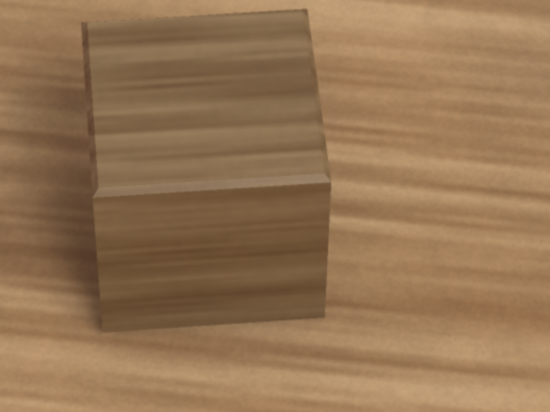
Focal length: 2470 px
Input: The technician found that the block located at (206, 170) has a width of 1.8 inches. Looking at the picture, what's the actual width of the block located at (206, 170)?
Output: 1.8 inches
